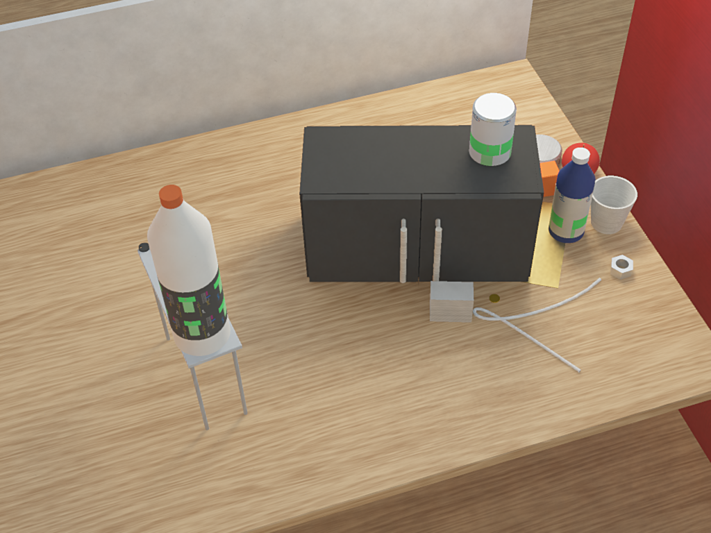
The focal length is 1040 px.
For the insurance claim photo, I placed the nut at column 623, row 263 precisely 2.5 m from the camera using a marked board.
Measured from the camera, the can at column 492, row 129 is 2.24 m away.
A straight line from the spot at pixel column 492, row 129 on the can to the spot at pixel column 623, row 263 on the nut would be 0.52 m long.
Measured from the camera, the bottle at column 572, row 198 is 2.44 m away.
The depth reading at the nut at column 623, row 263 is 2.5 m.
